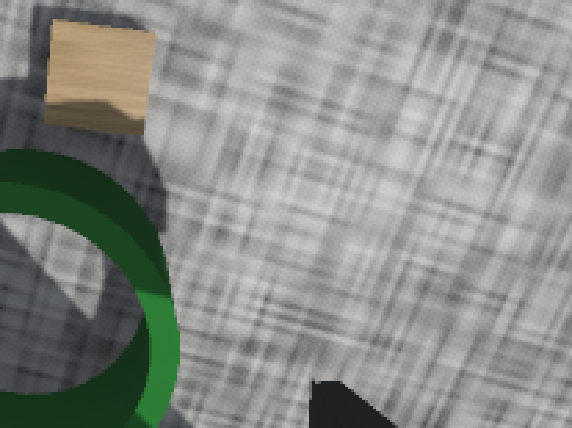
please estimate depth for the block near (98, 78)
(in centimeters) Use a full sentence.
The camera sees the block near (98, 78) at a depth of 18.6 cm.
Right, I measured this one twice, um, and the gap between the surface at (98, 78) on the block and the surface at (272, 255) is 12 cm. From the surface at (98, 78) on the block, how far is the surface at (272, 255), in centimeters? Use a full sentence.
A string stretched from the surface at (98, 78) on the block to the surface at (272, 255) would measure 12 cm.
